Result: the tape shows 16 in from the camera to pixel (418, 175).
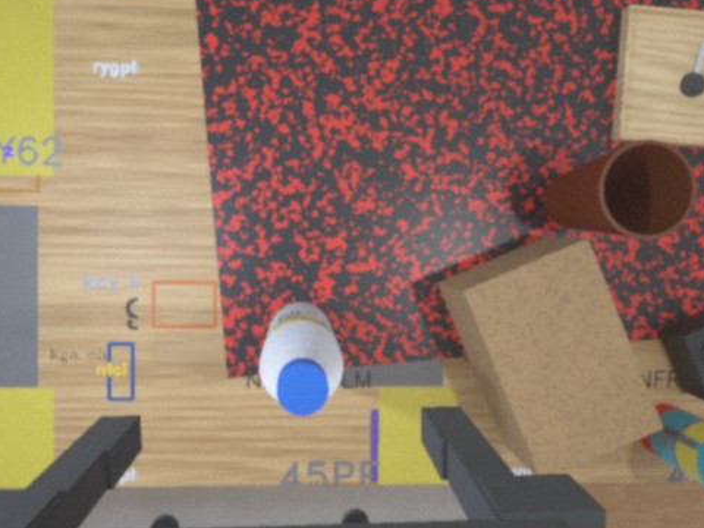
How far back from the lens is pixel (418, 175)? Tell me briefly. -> That's 16 in.
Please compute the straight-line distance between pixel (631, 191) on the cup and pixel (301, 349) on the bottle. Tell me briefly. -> It comes to 11.9 in.
